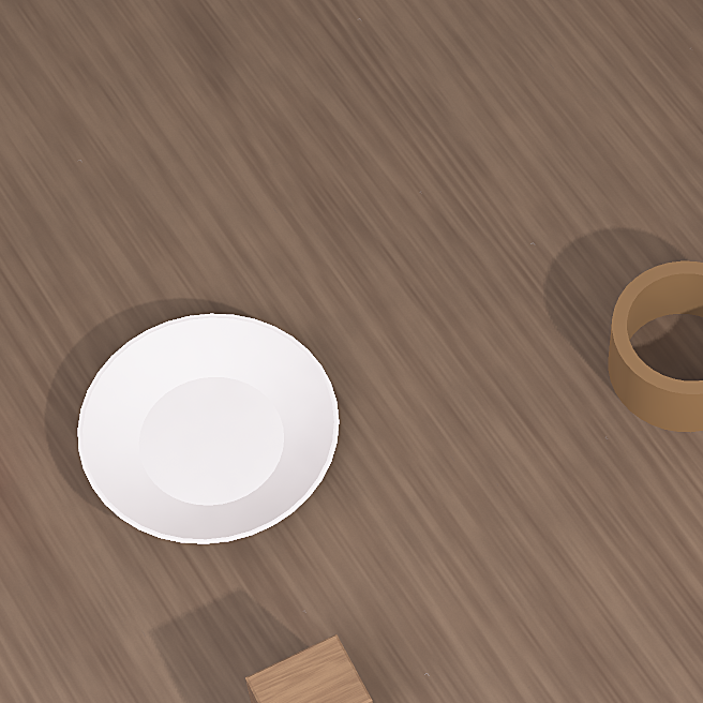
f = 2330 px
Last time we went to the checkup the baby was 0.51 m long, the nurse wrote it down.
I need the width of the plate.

Somewhere near 0.16 m.

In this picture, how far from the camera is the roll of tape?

Approximately 1.46 m.

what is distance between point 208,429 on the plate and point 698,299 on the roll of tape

0.32 m or so.

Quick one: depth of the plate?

Depth: 1.43 m.

